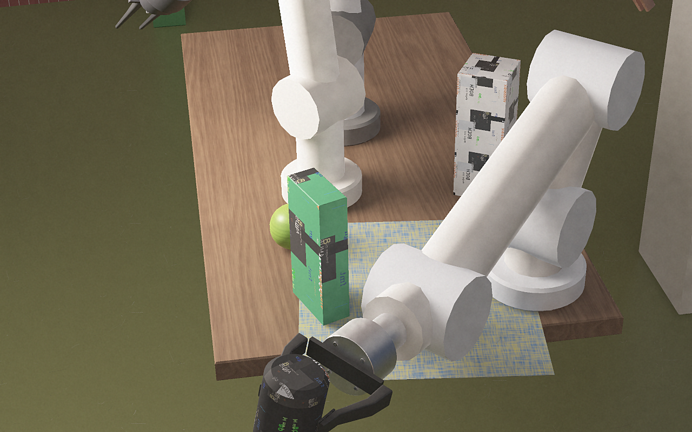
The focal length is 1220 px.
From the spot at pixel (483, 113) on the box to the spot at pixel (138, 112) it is 2.3 m.
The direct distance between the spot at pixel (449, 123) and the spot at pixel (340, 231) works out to 0.54 m.
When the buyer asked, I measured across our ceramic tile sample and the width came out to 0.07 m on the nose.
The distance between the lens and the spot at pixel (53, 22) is 4.37 m.
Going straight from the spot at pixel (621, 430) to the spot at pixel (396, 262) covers 1.39 m.
